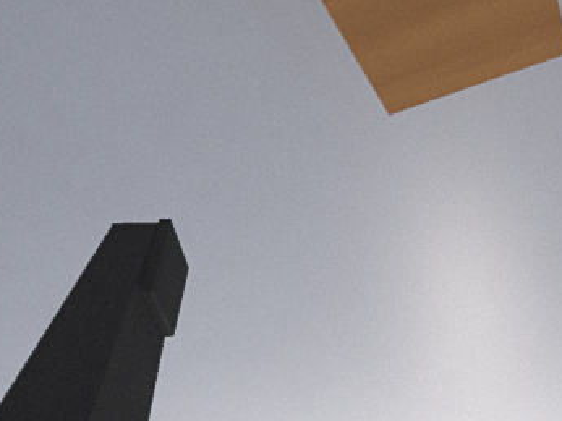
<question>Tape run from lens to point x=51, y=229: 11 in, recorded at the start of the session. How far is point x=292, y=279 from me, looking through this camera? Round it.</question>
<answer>Approximately 12 in.</answer>
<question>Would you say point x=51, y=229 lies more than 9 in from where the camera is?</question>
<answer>Yes.</answer>
